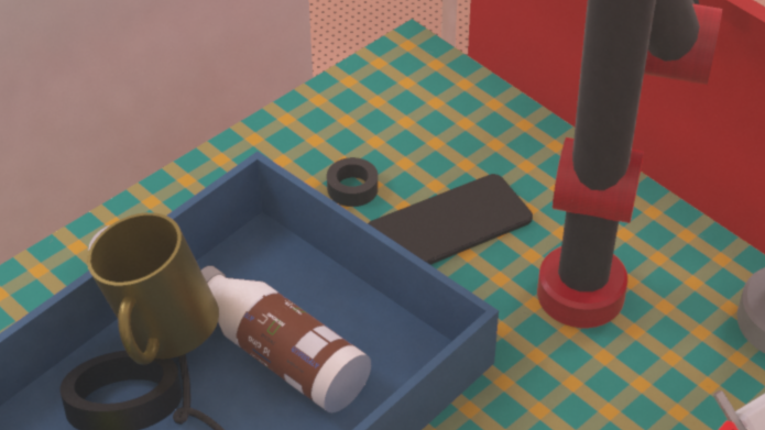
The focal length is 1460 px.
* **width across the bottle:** 0.06 metres
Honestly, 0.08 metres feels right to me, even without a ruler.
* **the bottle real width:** 0.06 metres
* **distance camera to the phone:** 1.45 metres
